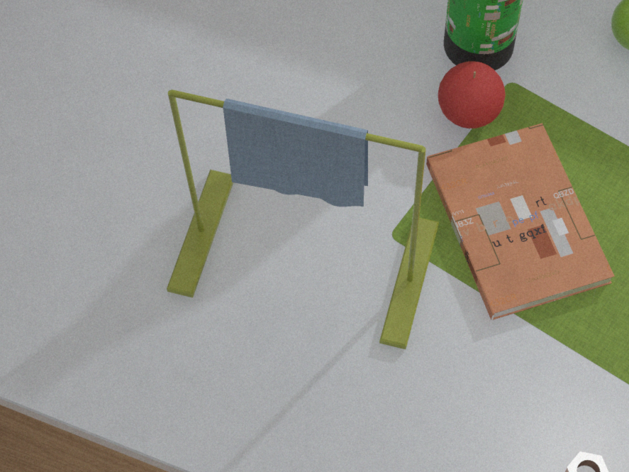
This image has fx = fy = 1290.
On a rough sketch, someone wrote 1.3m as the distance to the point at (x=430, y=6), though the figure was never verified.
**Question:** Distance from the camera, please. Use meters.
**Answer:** The point at (x=430, y=6) sits about 1.6m away.

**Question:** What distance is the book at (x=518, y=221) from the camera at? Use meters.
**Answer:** Close to 1.5m.

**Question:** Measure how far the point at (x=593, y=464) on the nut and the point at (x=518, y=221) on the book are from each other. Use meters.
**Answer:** Close to 0.3m.

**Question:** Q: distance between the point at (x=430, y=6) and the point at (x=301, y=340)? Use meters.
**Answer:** Around 0.5m, point to point.

